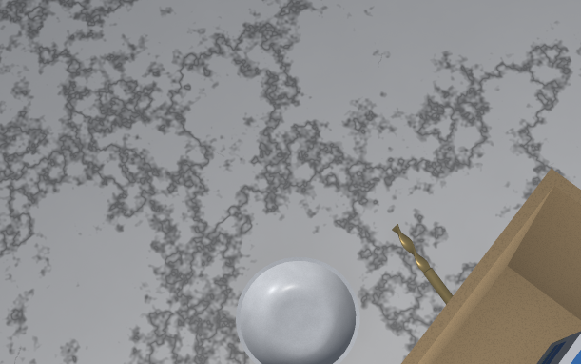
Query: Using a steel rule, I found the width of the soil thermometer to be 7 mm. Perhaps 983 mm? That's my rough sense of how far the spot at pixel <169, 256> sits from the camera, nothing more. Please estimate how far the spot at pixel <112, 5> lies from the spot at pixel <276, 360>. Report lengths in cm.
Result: 32.2
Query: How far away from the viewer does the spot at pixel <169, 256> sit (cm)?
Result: 89.9
